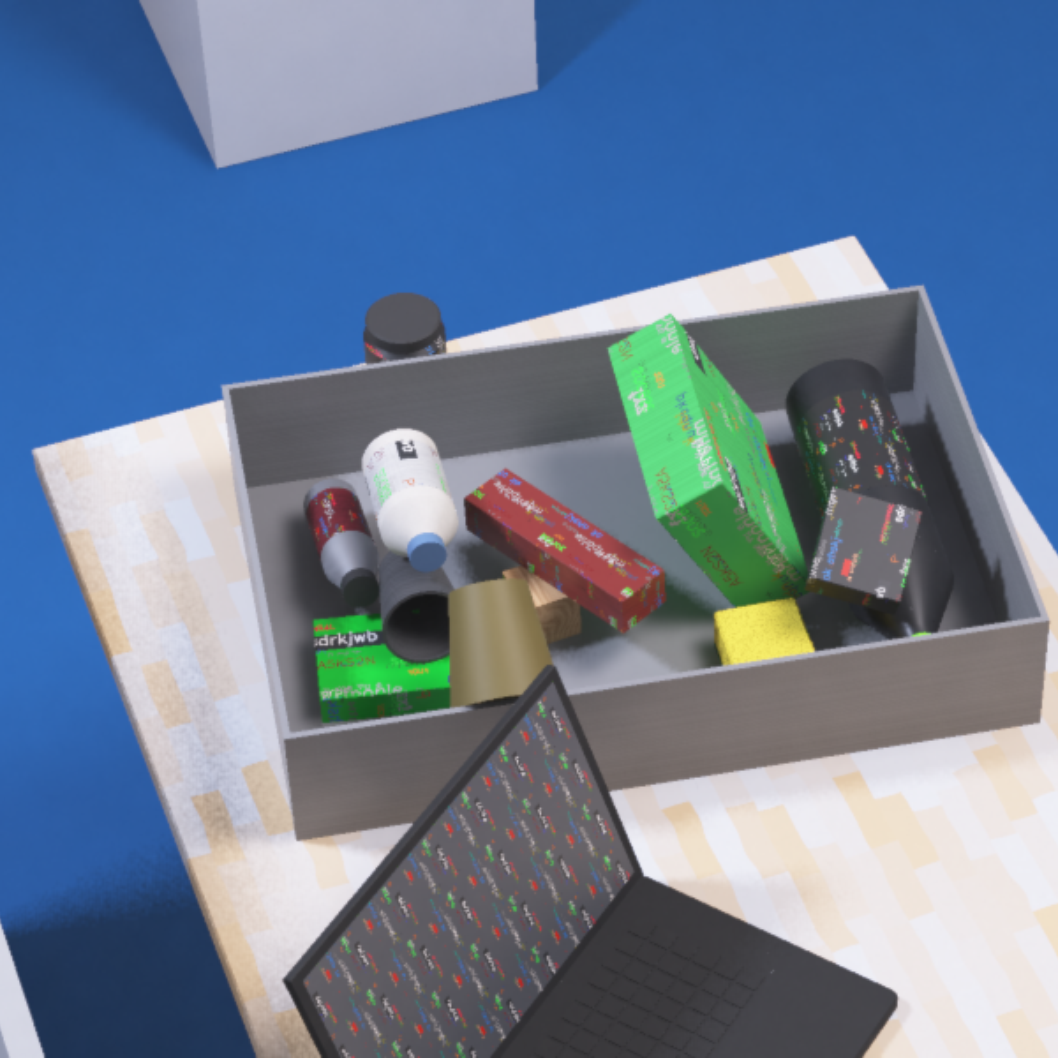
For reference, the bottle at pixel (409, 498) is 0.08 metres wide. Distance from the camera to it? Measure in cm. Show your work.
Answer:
Physical span ~ 8.0 cm (given)
Edges: (374, 511), (448, 490)
Span in the image = sqrt((448 - 374)**2 + (511 - 490)**2) = 77 px
Focal length ~ 3790 px
Depth = focal length * physical span / span in the image = 3790 * 8.0 / 77 = 393.8 cm
